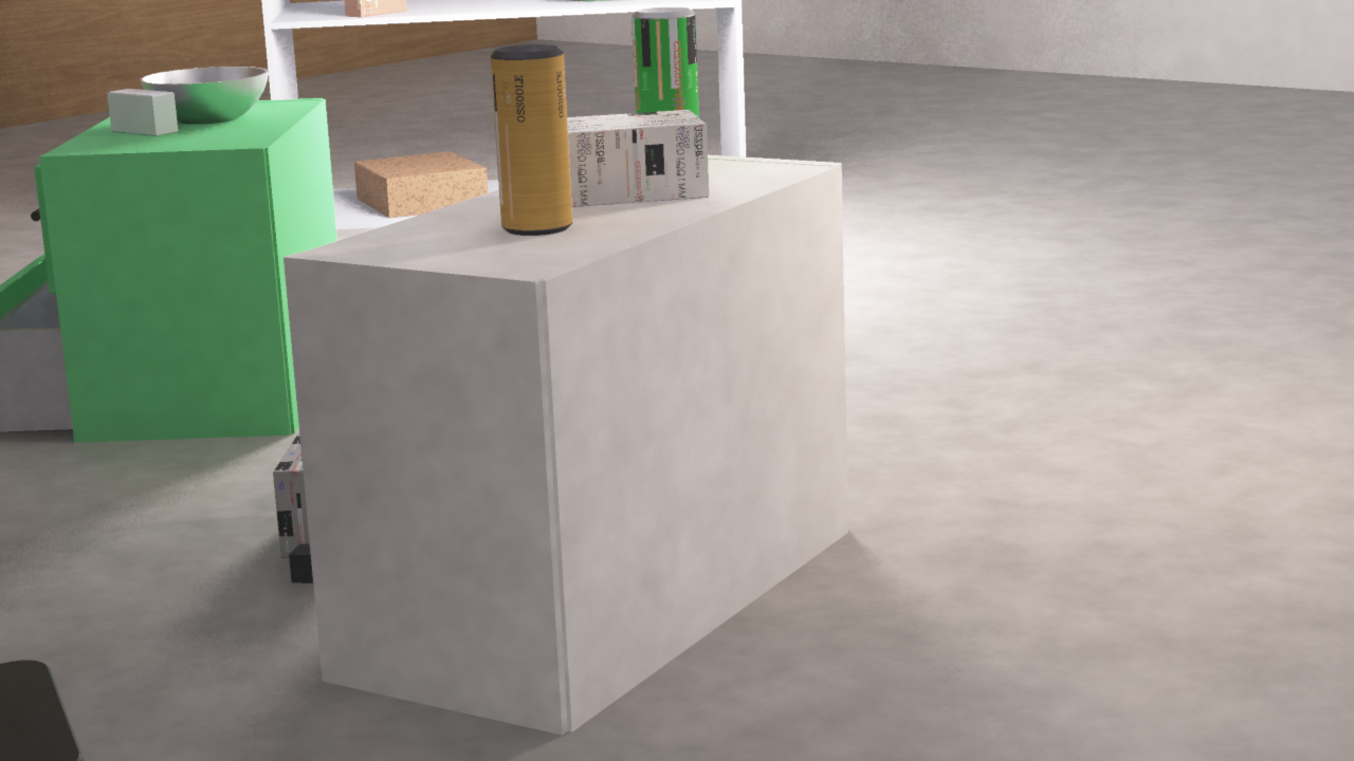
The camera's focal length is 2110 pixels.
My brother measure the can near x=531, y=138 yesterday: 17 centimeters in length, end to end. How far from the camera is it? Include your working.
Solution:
Actual size ≈ 17.0 cm, as given
Opposite edges: (526, 44), (536, 234)
Size in the image = √((536 - 526)² + (234 - 44)²) = 190 px
Distance from the camera = focal length · actual size / size in the image = 2110 · 17.0 / 190 = 188.8 cm
